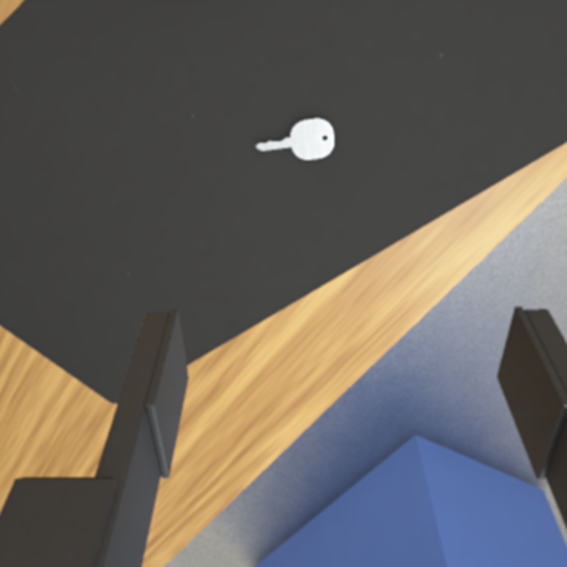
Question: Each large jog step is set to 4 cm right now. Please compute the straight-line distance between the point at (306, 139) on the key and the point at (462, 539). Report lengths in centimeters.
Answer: 132 cm

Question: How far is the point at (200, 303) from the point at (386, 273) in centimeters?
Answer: 14 cm

